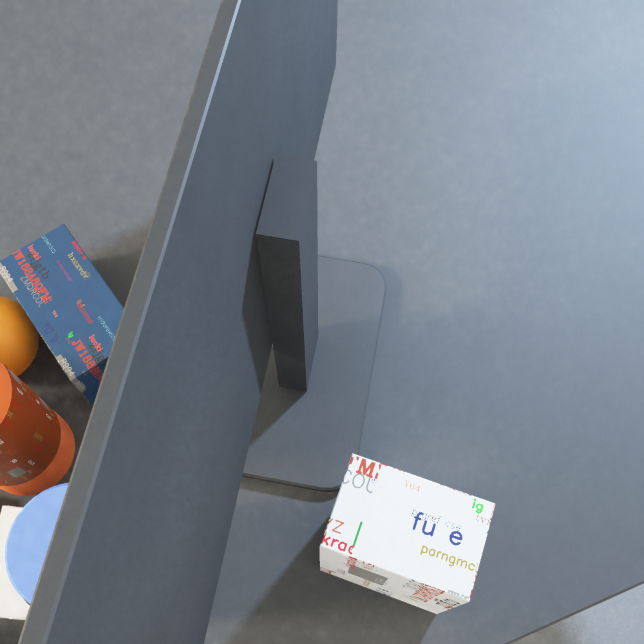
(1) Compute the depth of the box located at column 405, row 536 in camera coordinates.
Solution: Approximately 49.9 centimeters.
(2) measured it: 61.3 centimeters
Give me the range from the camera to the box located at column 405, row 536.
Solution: 61.3 centimeters.
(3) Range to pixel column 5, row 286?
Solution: Approximately 90.3 centimeters.
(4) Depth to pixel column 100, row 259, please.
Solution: Approximately 91.8 centimeters.
